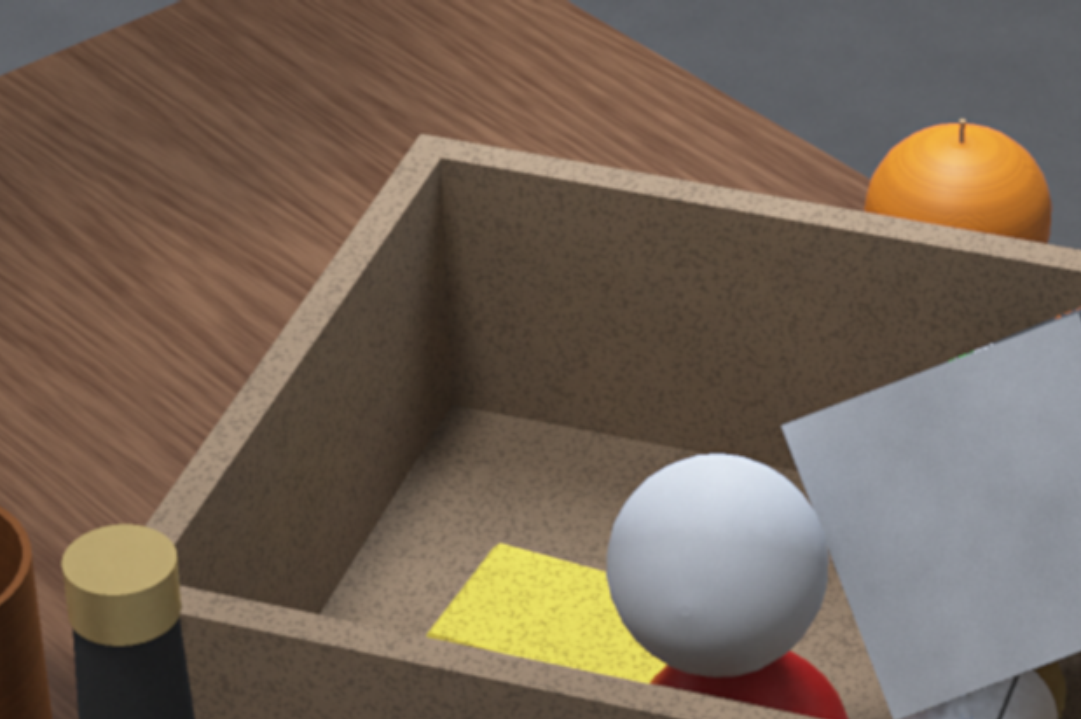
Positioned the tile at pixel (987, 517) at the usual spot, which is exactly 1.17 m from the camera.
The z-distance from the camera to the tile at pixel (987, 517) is 1.17 m.
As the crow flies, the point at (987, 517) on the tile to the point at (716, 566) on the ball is 0.09 m.
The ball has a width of 0.06 m.
